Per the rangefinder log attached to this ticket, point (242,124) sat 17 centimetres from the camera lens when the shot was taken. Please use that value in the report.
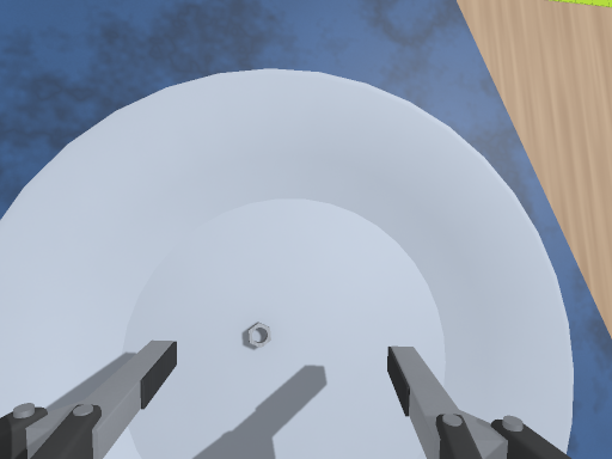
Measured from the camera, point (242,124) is 17 centimetres away.
